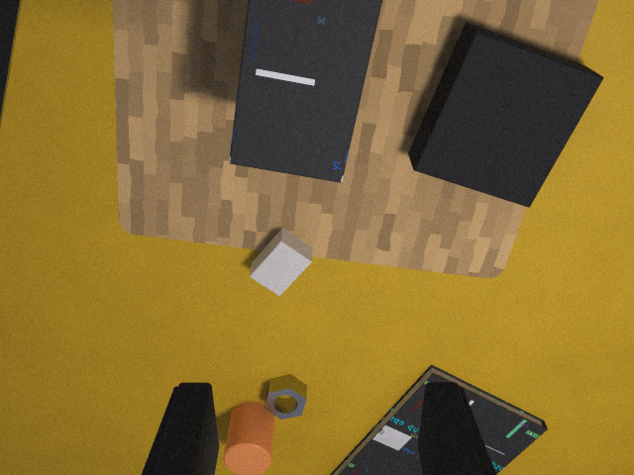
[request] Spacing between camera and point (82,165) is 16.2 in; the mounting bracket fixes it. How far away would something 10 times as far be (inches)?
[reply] 162 in.
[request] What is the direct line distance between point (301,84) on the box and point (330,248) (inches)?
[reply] 7 in.
